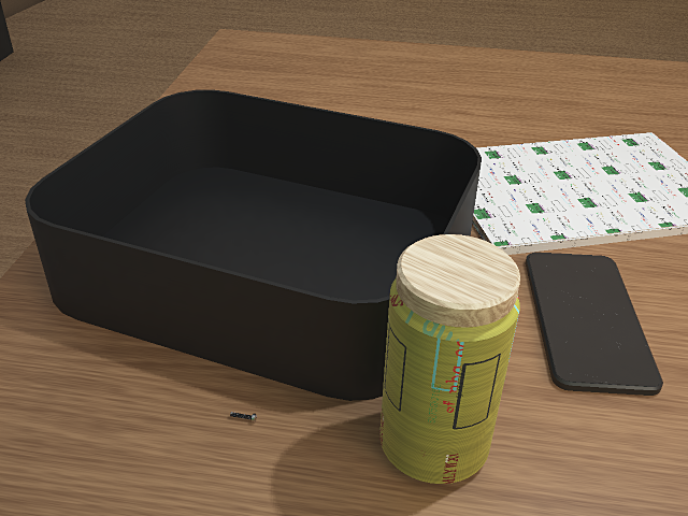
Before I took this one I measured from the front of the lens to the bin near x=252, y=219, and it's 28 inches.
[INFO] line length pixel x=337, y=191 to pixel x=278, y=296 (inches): 11.3
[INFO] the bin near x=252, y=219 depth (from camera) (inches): 28
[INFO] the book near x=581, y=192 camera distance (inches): 29.5
